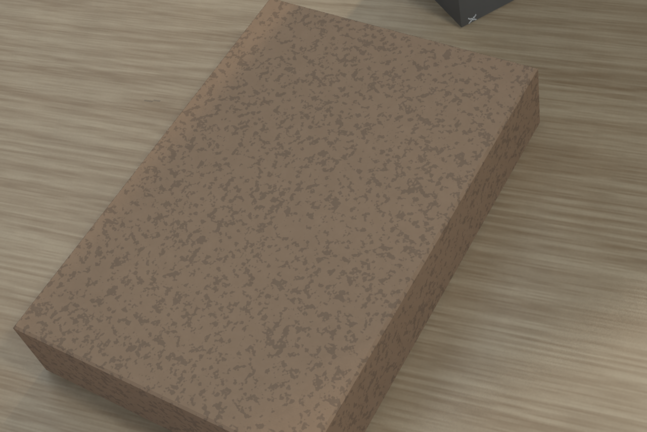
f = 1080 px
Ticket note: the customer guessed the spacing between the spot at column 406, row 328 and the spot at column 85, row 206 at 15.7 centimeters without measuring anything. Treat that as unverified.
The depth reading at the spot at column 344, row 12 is 42.1 centimeters.
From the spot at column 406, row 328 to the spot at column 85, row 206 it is 13.4 centimeters.
